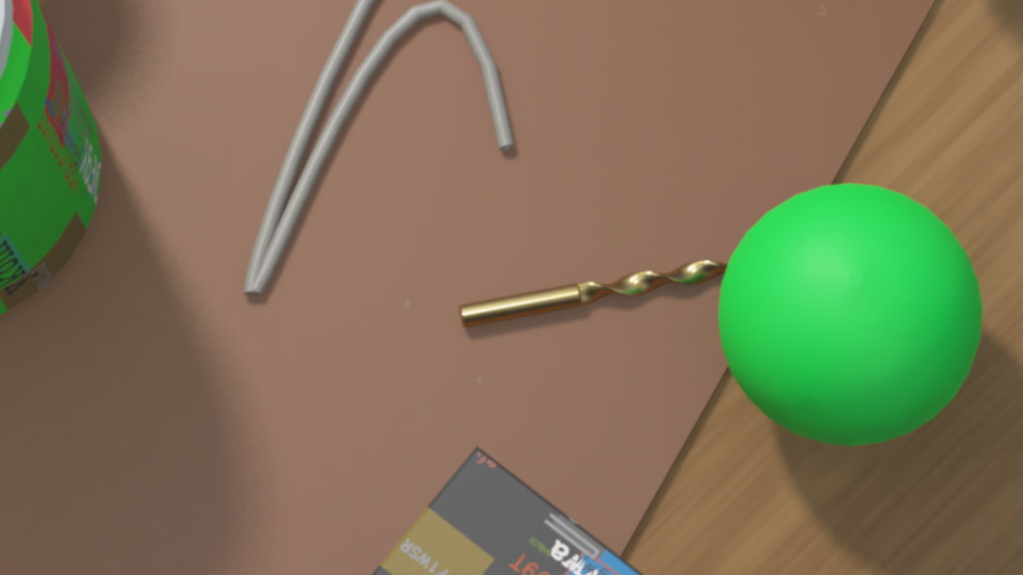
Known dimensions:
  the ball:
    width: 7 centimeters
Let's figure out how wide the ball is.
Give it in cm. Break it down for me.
Real size: about 7.0 cm (as stated)
There's nothing to calculate: the width is 7.0 cm.
